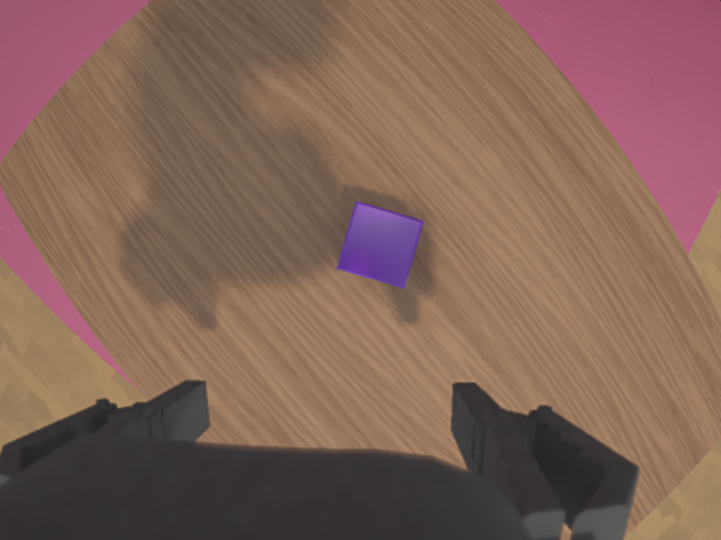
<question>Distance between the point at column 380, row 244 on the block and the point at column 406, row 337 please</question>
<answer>~6.2 cm</answer>
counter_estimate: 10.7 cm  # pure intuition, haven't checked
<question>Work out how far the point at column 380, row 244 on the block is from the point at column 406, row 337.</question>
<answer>~6.2 cm</answer>
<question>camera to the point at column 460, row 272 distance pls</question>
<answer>~24 cm</answer>
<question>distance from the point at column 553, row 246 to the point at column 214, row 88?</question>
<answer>~21.8 cm</answer>
